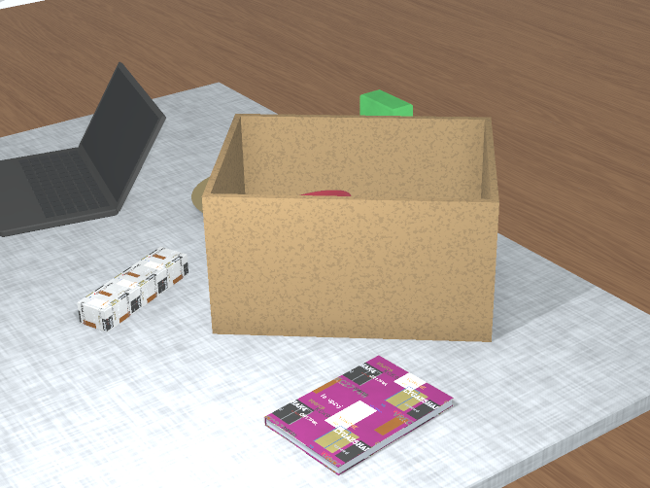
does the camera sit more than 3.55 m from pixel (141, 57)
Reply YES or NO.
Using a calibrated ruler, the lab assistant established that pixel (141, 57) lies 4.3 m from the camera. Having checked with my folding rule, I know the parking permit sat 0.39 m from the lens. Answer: YES.
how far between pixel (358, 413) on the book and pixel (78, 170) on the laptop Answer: 0.74 m.
